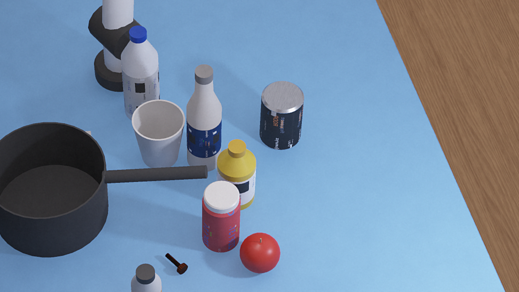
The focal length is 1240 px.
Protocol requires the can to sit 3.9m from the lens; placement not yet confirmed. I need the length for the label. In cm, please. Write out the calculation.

Distance ≈ 217.6 cm
Edges: (279, 150), (283, 80)
Apparent span = √((283 - 279)² + (150 - 80)²) = 70 px
True span = distance × apparent span / focal length = 217.6 × 70 / 1240 = 12.3 cm
